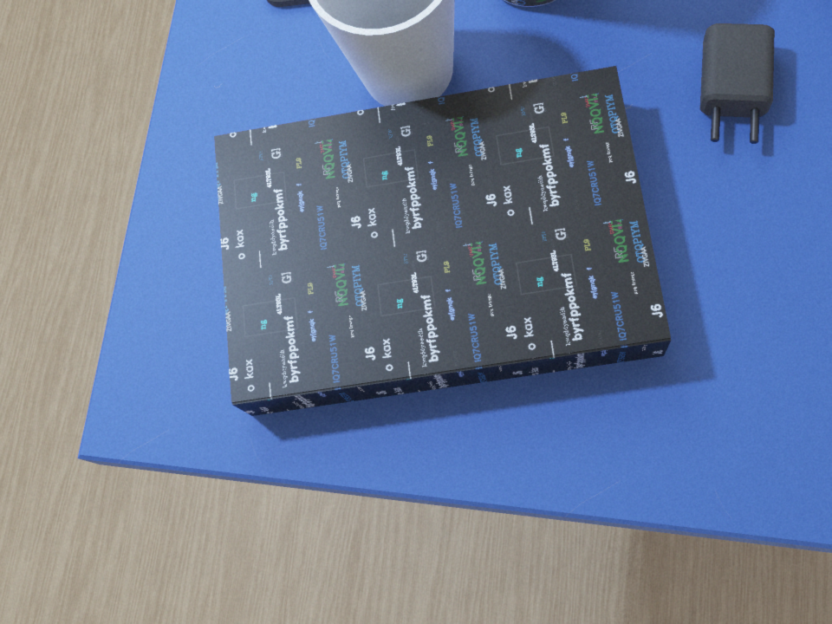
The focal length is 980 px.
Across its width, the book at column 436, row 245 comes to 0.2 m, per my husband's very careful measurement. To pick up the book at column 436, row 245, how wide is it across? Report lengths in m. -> 0.2 m
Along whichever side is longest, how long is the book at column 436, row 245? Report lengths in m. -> 0.284 m
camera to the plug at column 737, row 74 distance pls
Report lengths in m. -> 0.669 m
